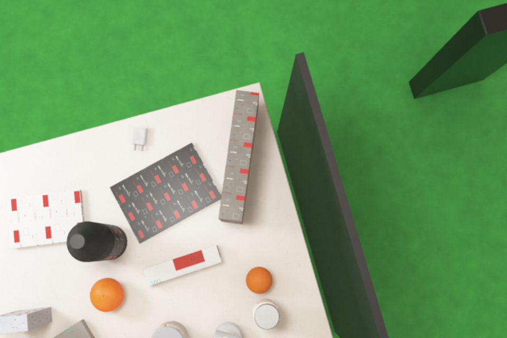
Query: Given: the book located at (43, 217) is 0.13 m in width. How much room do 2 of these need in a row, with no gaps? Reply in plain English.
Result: That would be 0.26 m.
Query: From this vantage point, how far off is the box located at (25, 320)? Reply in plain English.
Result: 1.49 m.
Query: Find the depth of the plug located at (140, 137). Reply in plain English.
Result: Depth: 1.71 m.
